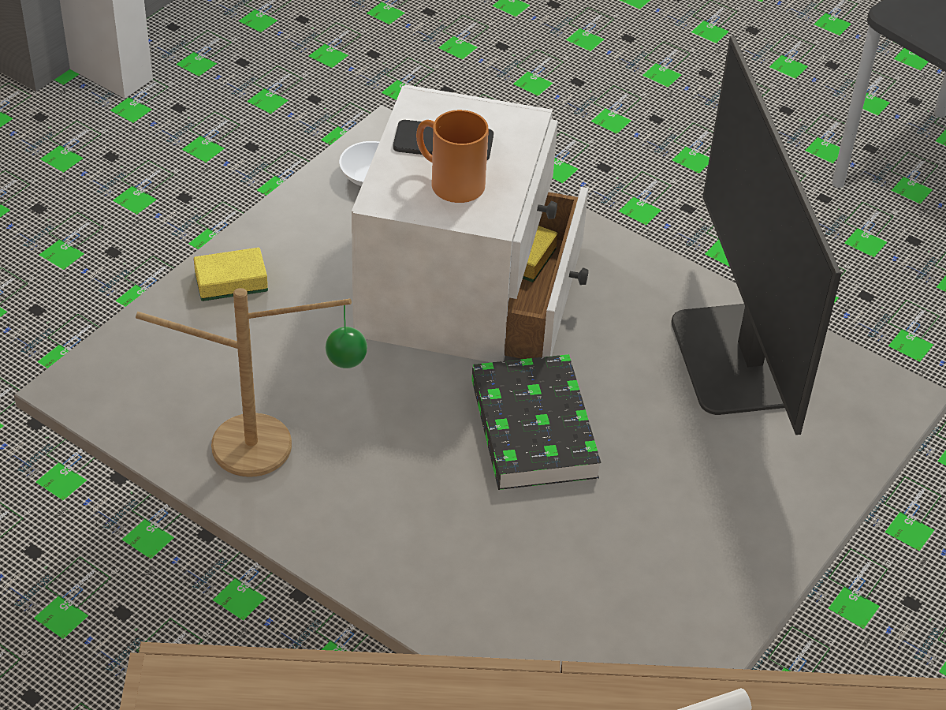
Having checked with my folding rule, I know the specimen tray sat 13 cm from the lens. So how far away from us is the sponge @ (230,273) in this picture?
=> 287 cm.
